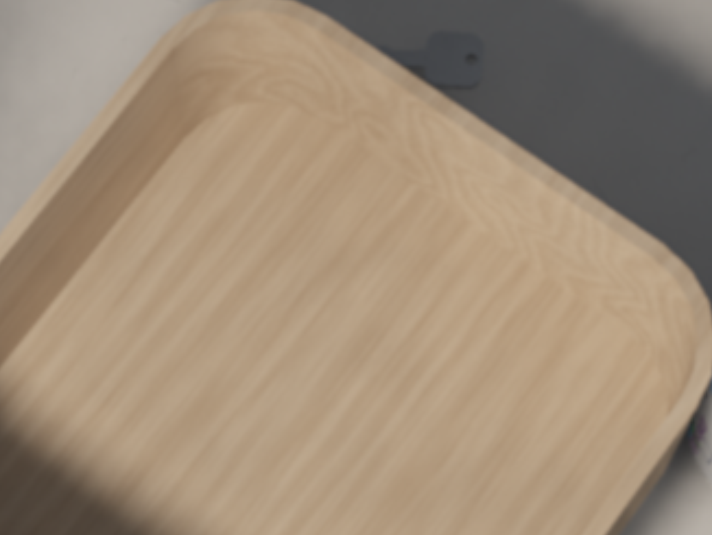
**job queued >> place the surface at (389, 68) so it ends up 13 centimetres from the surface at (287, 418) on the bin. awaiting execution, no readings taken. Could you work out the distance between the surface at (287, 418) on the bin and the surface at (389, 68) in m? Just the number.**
0.116

